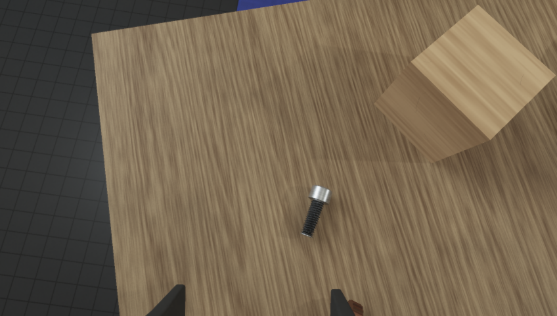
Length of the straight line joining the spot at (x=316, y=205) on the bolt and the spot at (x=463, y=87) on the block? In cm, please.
9.4 cm
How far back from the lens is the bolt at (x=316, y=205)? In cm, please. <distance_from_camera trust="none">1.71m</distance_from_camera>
17.5 cm
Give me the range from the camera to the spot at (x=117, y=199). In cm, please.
17.9 cm
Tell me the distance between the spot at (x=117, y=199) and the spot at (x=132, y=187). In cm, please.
1 cm
